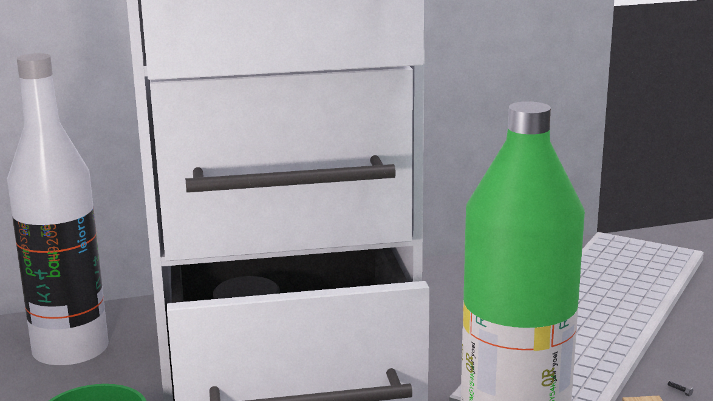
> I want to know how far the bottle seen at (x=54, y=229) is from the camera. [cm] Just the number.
99.2
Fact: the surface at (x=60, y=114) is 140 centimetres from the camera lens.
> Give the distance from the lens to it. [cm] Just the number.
140
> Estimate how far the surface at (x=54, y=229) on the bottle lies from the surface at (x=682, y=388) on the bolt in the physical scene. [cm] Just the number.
60.1
